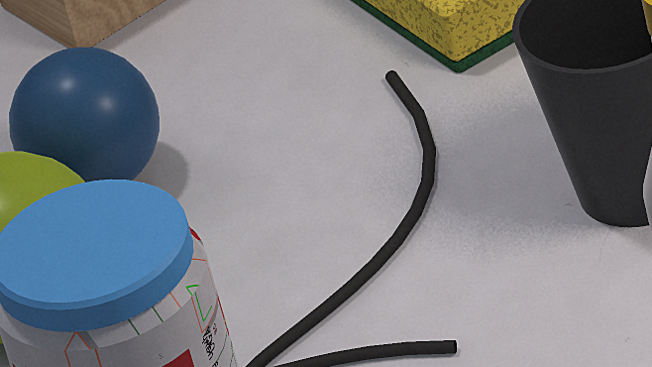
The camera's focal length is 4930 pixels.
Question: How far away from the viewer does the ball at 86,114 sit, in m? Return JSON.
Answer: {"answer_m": 2.15}

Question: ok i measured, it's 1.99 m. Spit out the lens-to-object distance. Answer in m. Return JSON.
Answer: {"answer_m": 1.99}

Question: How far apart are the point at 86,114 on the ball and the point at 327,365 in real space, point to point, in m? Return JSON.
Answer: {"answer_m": 0.16}

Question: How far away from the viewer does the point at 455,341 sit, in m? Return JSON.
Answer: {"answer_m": 1.9}

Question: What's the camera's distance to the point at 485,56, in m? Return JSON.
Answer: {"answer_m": 2.05}

